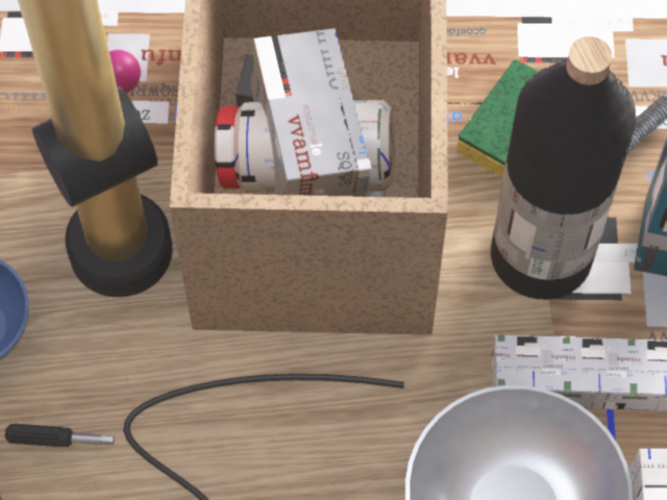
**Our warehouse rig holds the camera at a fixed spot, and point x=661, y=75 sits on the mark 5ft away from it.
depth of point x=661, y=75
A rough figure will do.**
5ft

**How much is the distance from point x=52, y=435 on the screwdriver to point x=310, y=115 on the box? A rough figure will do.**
1ft

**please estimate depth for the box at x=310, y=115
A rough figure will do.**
4ft

